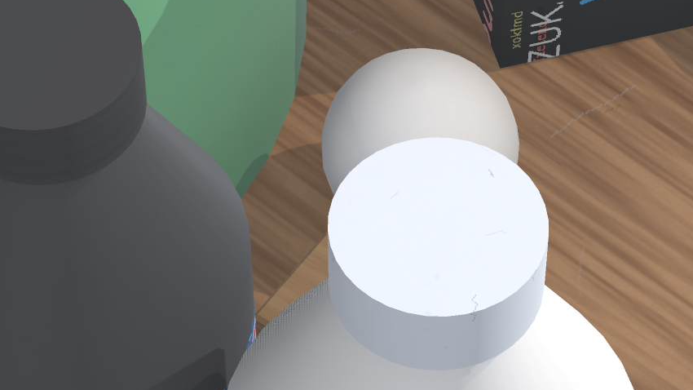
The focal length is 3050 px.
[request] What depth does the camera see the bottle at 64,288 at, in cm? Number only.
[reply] 45.6
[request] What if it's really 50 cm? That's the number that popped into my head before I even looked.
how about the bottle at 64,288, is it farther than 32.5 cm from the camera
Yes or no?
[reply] yes
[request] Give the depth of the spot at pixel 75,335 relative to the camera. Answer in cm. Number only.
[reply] 46
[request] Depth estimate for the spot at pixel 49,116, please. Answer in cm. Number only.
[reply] 43.5
